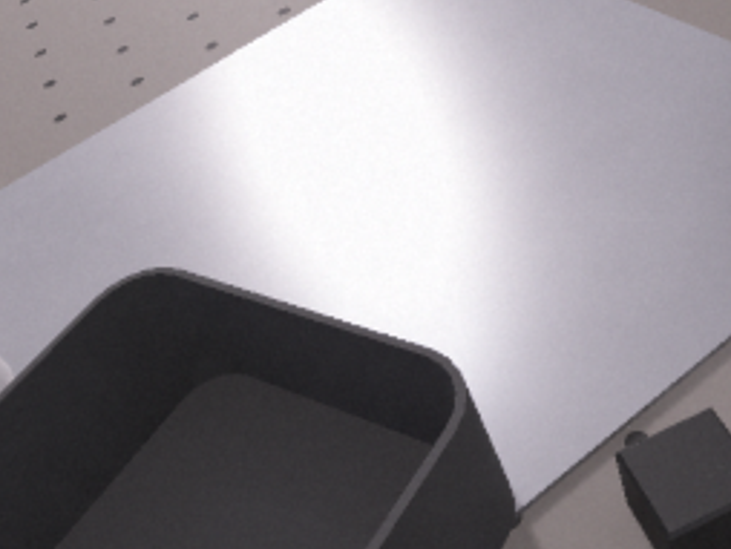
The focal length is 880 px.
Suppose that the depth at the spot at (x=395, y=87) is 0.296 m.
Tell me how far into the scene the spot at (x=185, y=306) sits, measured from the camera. 0.207 m
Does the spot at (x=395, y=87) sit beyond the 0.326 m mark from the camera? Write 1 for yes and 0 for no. 0
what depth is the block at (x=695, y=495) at 0.141 m
